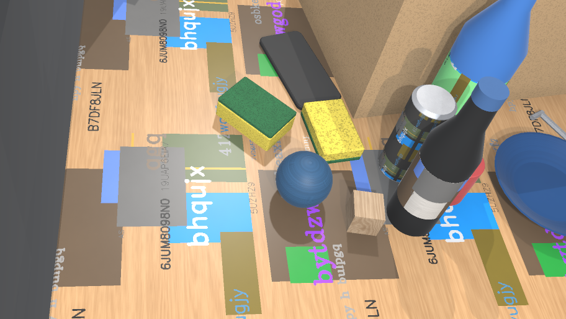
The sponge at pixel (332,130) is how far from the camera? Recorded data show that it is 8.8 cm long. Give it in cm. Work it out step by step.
Real size ~ 8.8 cm (from the question)
Endpoints: (320, 101), (344, 161)
Apparent size = sqrt((344 - 320)**2 + (161 - 101)**2) = 65 px
Focal length ~ 630 px
Distance = focal length * real size / apparent size = 630 * 8.8 / 65 = 85.3 cm
